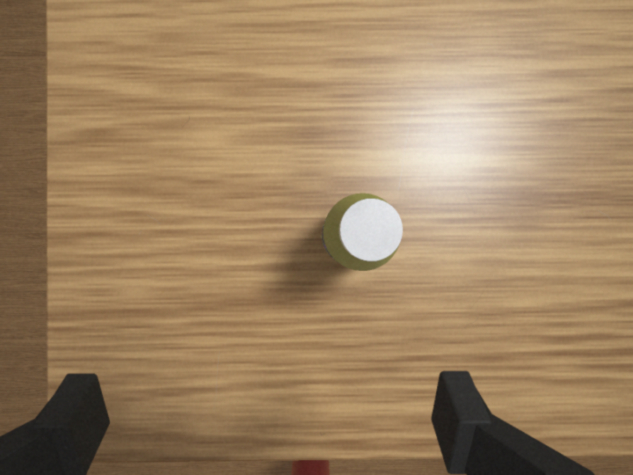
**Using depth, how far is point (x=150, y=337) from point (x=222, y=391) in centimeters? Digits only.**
7

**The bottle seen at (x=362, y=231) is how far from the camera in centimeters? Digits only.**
21.7

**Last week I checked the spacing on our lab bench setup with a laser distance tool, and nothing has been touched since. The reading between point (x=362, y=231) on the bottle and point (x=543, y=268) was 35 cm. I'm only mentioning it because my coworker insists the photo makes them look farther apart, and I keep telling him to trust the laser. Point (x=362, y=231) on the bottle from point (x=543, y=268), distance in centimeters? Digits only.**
35

